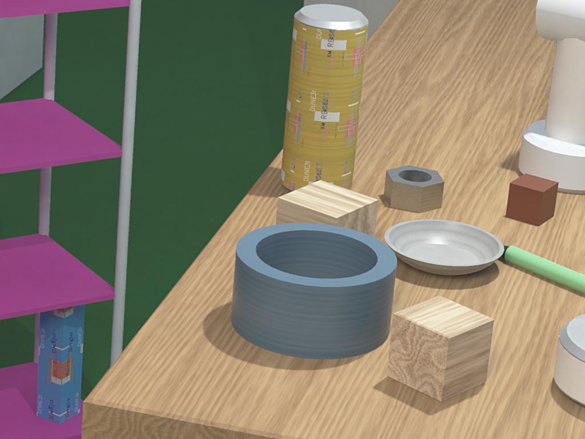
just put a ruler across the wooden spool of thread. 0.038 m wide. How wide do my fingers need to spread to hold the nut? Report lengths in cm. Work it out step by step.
Distance: about 146.2 cm
Edge pixels: (384, 185), (443, 192)
Size in pixels = sqrt((443 - 384)^2 + (192 - 185)^2) = 59 px
Focal length: about 2010 px
Actual size = distance * size in pixels / focal length = 146.2 * 59 / 2010 = 4.3 cm
